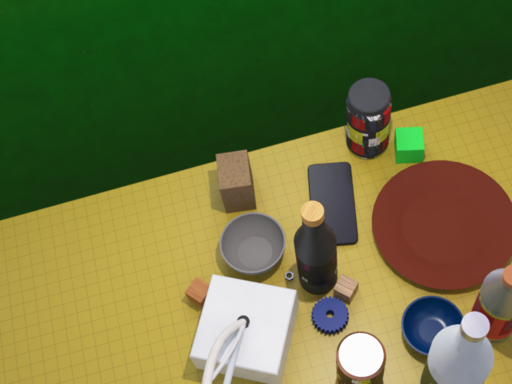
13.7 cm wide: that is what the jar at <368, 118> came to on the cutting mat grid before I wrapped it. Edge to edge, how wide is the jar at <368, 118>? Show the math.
Physical size ≈ 13.7 cm (from the question)
No estimate is needed, so the answer is 13.7 cm.
